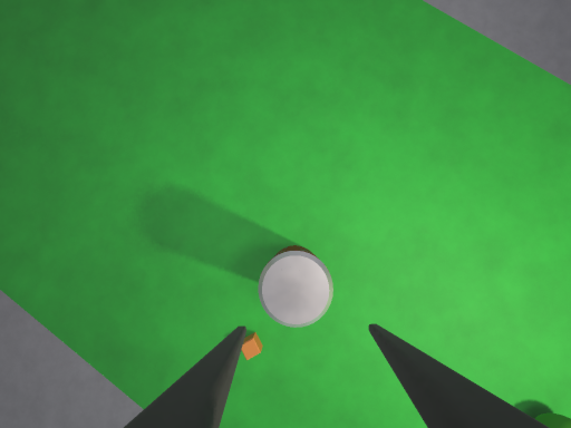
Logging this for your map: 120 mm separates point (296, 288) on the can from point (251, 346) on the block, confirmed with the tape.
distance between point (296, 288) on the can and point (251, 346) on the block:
120 mm
